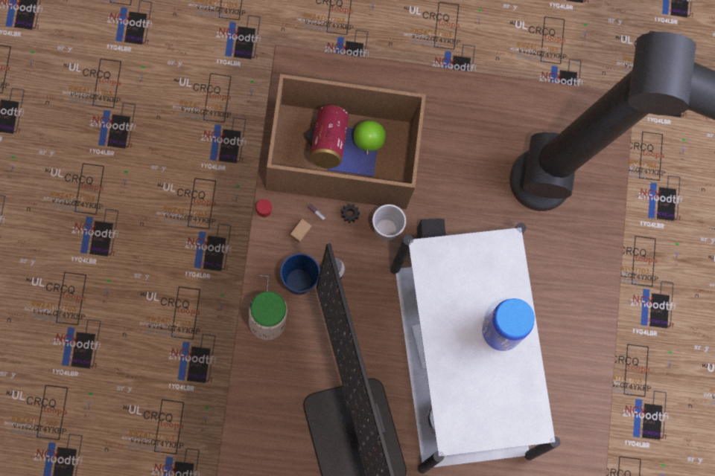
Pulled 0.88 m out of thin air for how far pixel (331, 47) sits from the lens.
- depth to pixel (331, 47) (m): 4.06
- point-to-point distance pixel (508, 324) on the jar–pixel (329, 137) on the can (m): 0.6
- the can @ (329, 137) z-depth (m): 3.05
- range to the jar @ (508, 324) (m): 2.7
